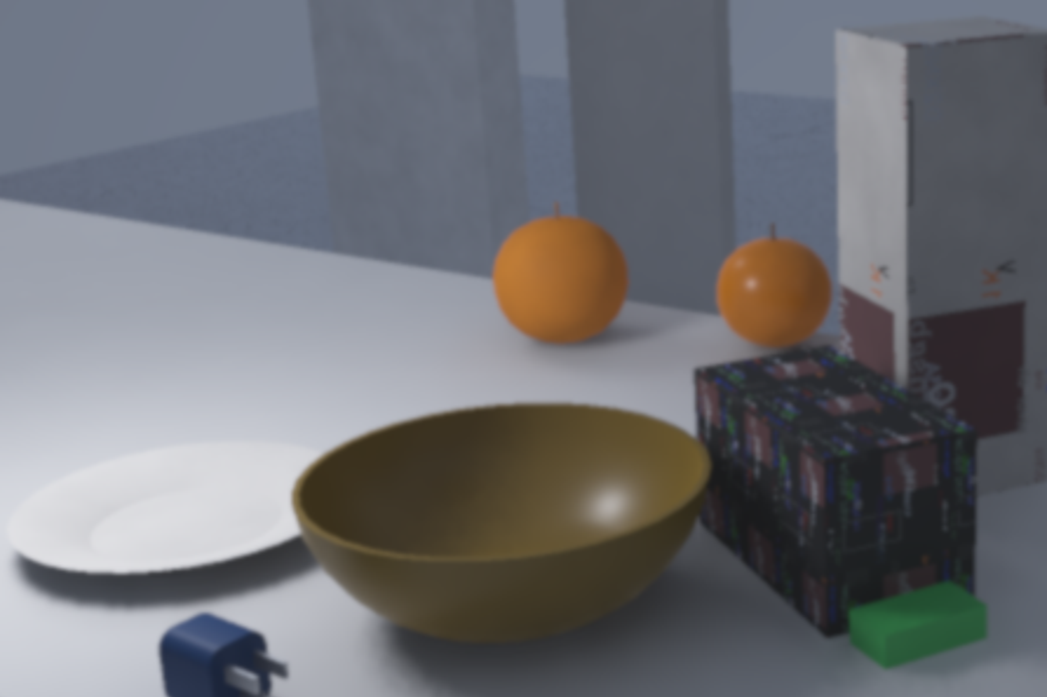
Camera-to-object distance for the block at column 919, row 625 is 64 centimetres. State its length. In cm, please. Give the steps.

Distance ~ 64.0 cm (from the question)
Opposite edges: (851, 644), (983, 605)
Apparent span = sqrt((983 - 851)**2 + (644 - 605)**2) = 138 px
Focal length ~ 1700 px
Real span = distance * apparent span / focal length = 64.0 * 138 / 1700 = 5.2 cm
